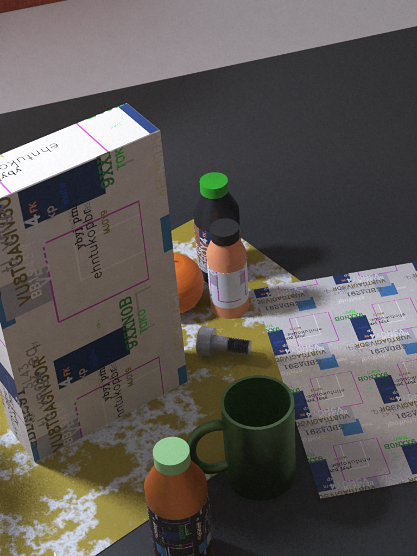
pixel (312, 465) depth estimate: 112cm
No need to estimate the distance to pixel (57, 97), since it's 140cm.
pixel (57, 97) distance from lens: 140cm
